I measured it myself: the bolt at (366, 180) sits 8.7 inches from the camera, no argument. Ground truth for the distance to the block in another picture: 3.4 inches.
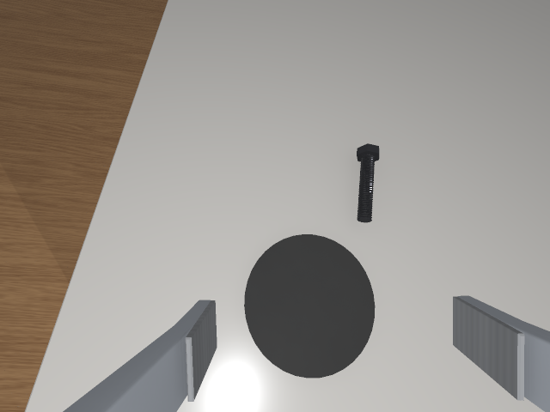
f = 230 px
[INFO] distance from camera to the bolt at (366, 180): 8.7 inches.
